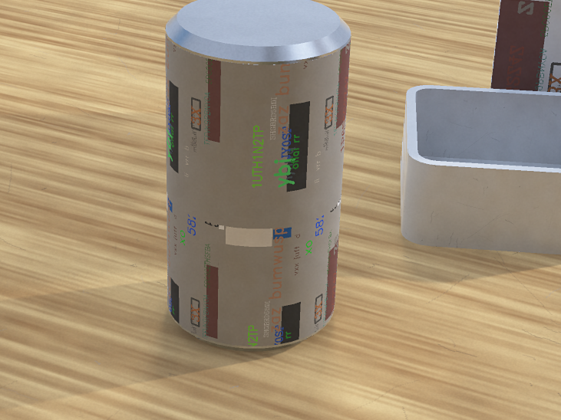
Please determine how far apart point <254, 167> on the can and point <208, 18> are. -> Point <254, 167> on the can and point <208, 18> are 56 mm apart.
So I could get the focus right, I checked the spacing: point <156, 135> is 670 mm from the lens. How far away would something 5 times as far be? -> Going by the figure you gave, it's 3350 mm.
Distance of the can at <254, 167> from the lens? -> Along the camera's viewing axis, the can at <254, 167> is 455 mm out.
